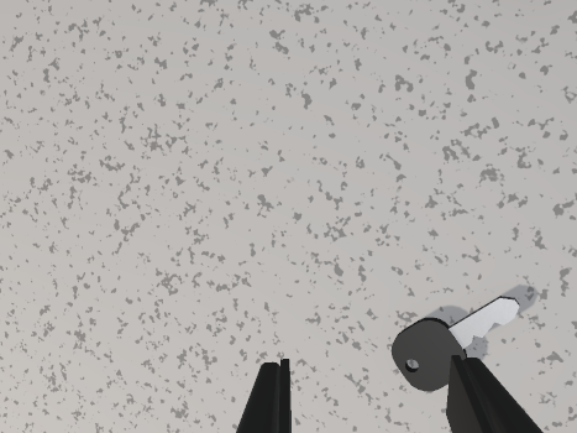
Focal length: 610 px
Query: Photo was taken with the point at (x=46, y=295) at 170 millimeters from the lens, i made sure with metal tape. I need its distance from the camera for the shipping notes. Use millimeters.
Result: 170 millimeters
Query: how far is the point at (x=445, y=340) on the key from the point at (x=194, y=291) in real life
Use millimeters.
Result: 62 millimeters
